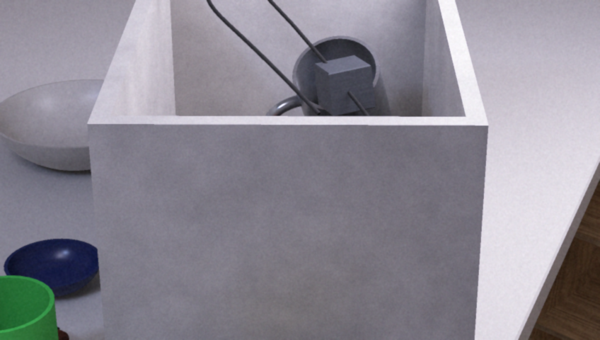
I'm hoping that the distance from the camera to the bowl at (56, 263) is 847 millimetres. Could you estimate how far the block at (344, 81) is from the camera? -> 1028 millimetres.
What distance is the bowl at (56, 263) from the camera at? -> 1120 millimetres.
